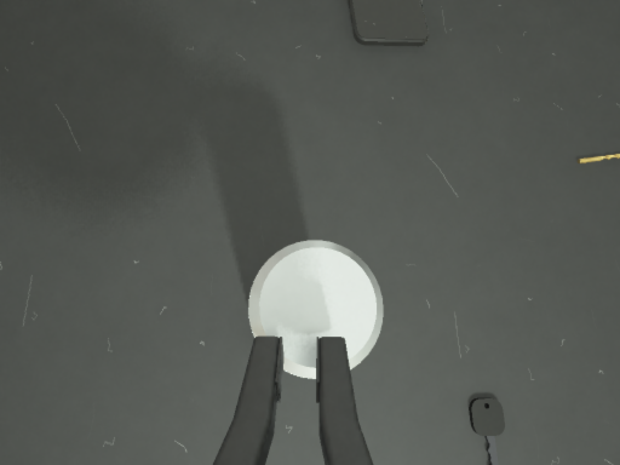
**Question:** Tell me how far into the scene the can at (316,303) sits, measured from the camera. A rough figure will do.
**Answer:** The depth is 14 centimetres.

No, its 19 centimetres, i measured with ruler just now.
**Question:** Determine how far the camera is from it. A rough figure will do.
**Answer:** It's 19 centimetres away.

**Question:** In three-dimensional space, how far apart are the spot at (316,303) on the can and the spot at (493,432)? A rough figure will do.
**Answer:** 29 centimetres

